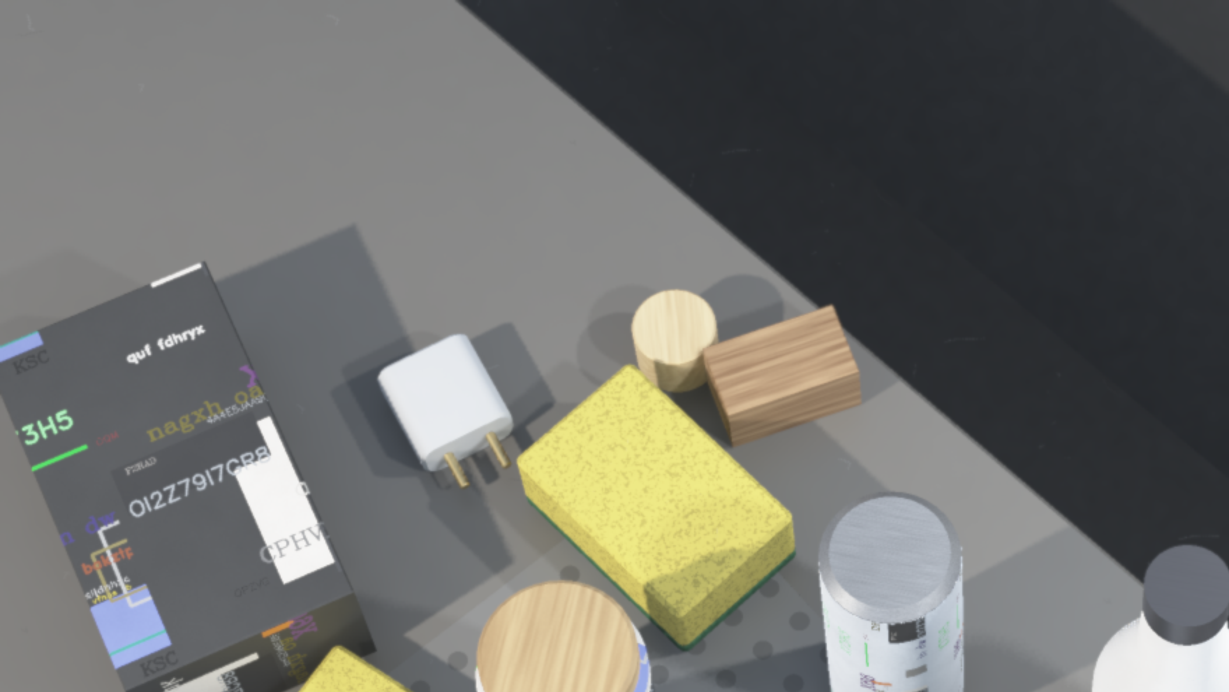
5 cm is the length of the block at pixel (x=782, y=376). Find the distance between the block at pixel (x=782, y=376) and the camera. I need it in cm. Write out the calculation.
Physical span = 5.0 cm, as given
Edge pixels: (714, 398), (851, 353)
Apparent span = sqrt((851 - 714)^2 + (398 - 353)^2) = 144 px
Focal length ≈ 3820 px
Depth = focal length * physical span / apparent span = 3820 * 5.0 / 144 = 132.6 cm
